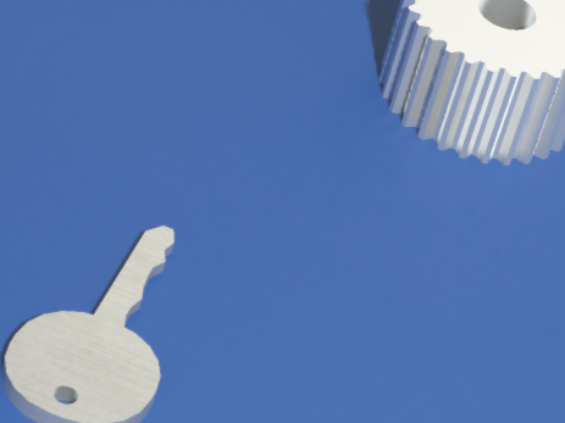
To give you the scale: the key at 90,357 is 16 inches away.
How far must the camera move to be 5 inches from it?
11 inches.
